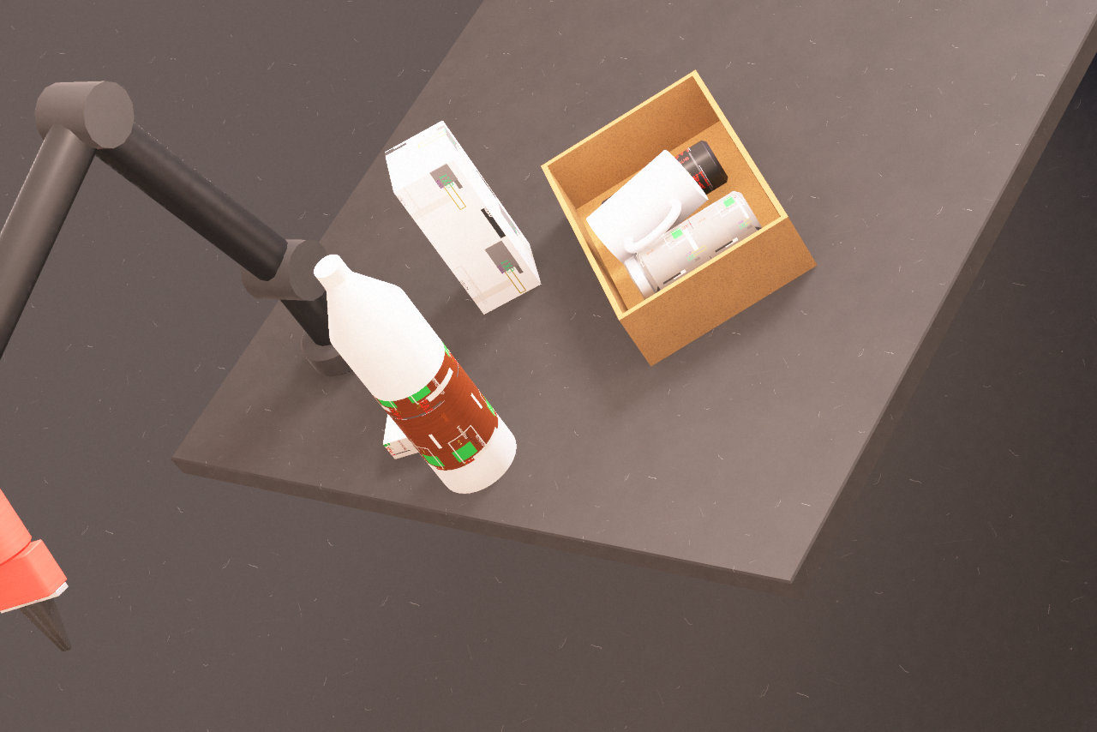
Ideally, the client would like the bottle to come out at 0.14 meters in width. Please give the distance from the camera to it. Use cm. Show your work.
True size: about 8.6 cm
Edge pixels: (374, 396), (442, 344)
Apparent size = sqrt((442 - 374)^2 + (396 - 344)^2) = 86 px
Focal length: about 2590 px
Distance = focal length * true size / apparent size = 2590 * 8.6 / 86 = 259.0 cm
